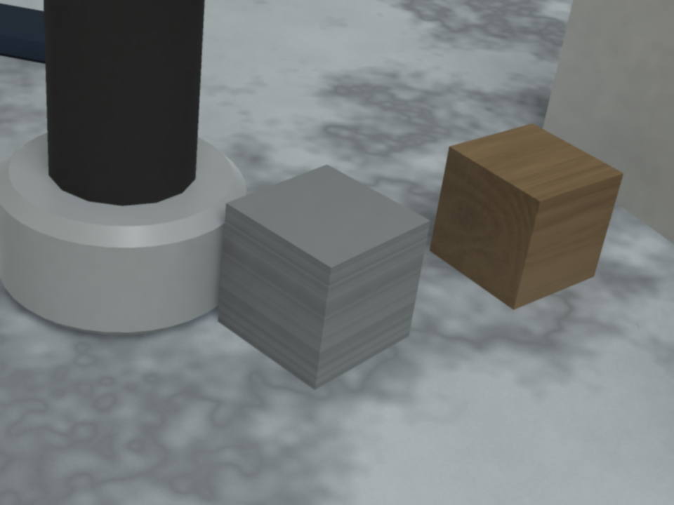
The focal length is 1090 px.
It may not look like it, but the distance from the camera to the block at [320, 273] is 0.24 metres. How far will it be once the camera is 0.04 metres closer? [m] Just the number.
0.2
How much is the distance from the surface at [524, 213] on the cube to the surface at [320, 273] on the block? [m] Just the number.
0.07
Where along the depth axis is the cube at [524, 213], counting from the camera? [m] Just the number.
0.28
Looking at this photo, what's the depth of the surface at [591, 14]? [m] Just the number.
0.35
